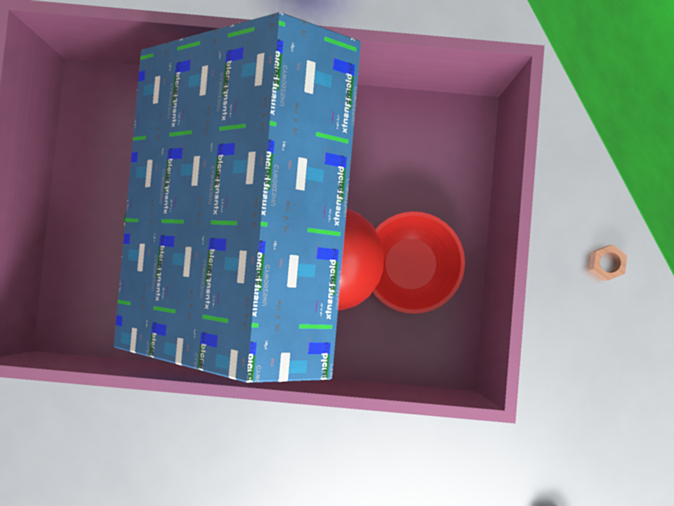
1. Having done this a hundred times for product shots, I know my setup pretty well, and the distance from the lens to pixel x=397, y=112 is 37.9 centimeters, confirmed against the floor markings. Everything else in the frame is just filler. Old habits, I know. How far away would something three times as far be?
113.7 centimeters.
